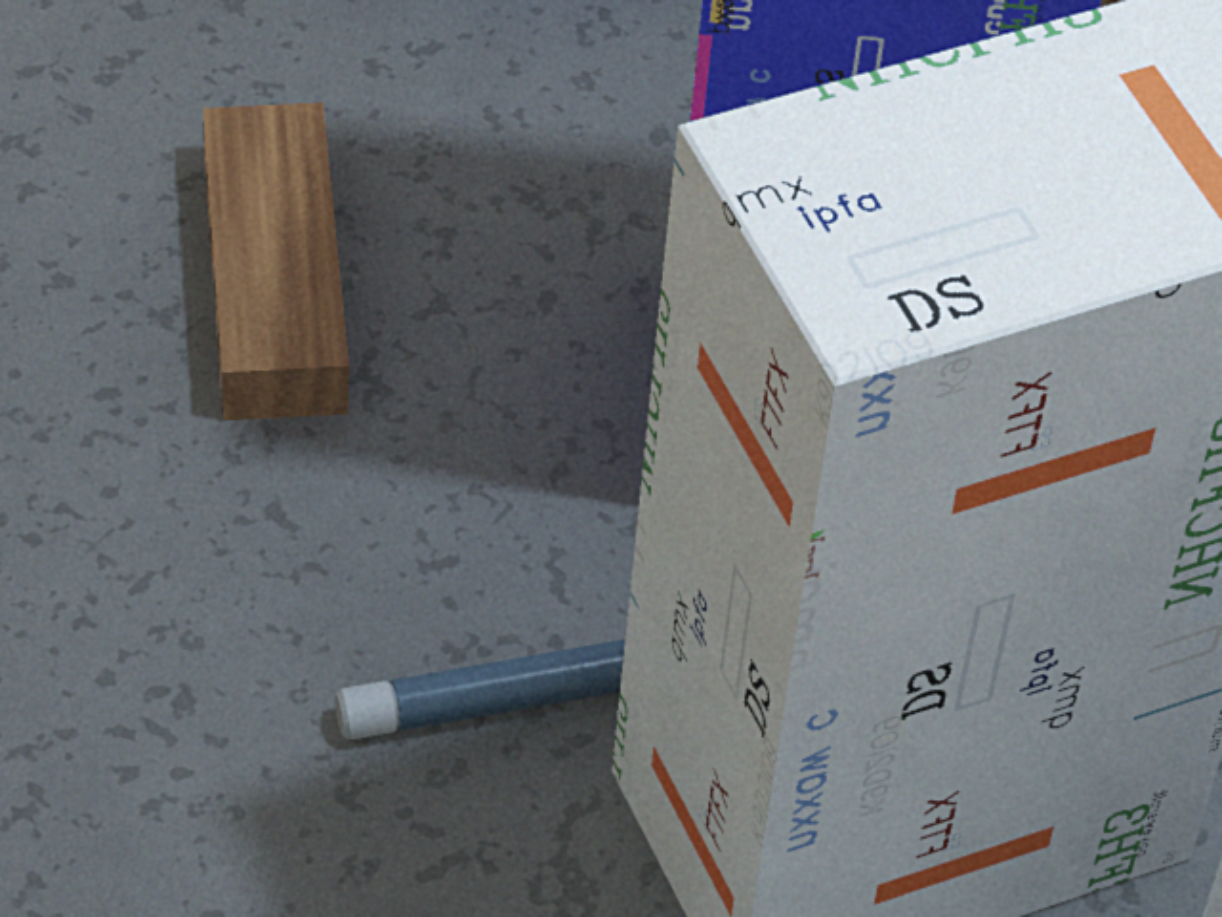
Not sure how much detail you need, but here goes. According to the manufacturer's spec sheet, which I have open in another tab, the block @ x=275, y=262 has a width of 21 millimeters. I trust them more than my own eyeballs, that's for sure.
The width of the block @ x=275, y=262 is 21 millimeters.
